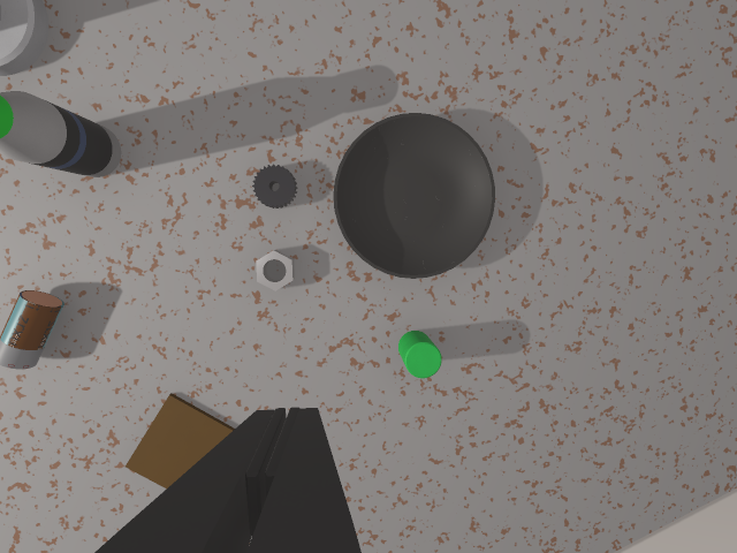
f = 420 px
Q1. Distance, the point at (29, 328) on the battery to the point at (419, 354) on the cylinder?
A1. About 333 mm

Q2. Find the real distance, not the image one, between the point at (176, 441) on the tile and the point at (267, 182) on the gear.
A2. About 260 mm

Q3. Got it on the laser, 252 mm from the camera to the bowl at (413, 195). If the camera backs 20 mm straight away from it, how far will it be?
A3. 272 mm

